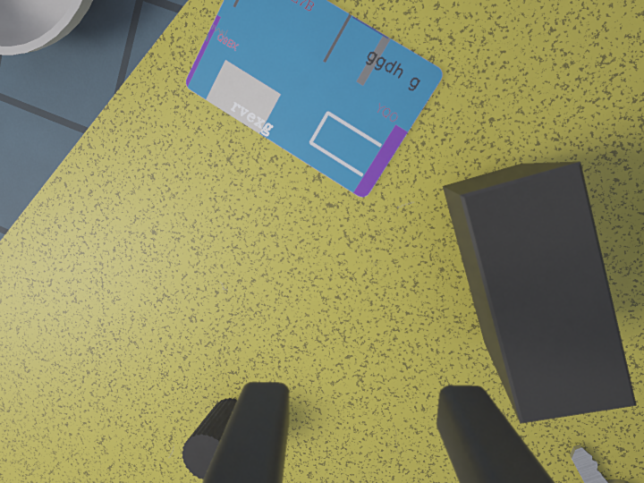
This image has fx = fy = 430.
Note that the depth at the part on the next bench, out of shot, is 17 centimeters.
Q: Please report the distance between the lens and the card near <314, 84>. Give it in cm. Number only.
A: 16.3
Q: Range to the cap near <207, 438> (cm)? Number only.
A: 16.7
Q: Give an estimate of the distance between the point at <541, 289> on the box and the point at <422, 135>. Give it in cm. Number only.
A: 7.5
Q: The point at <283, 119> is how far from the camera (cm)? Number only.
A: 16.8
